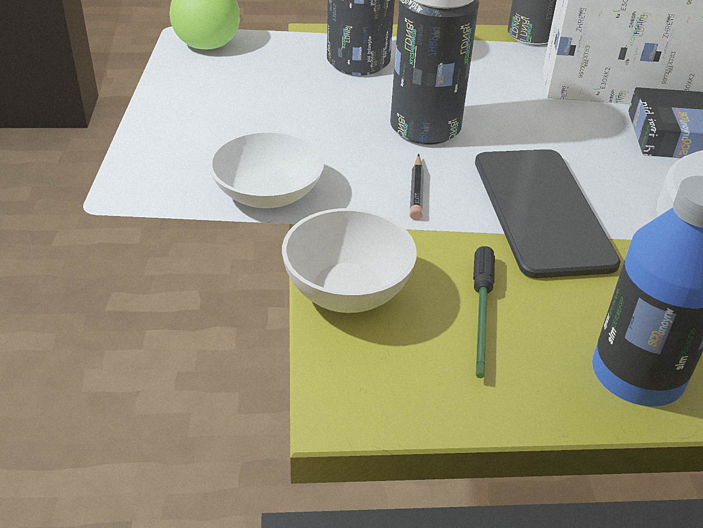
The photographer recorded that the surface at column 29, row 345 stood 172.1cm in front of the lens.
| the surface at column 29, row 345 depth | 172.1cm. |
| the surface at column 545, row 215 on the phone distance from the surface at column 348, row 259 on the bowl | 16.2cm. |
